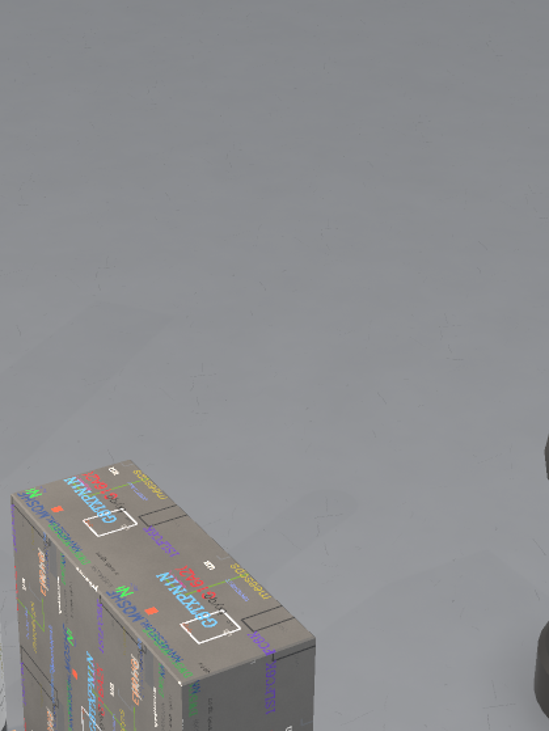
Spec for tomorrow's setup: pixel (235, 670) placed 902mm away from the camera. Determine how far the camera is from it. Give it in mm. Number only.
699
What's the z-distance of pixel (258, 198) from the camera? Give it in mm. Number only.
1672
